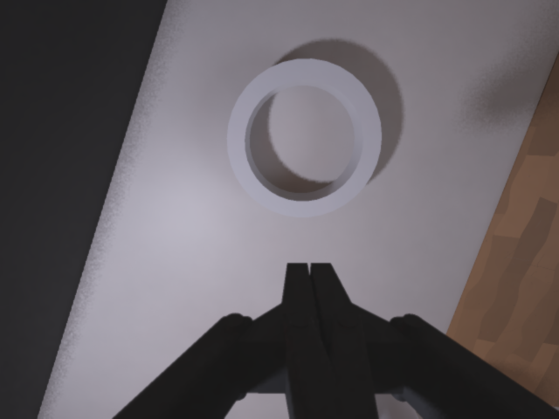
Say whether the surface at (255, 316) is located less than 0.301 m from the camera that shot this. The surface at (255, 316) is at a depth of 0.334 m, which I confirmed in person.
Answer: no
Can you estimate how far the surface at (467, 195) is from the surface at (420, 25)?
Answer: approx. 0.168 m
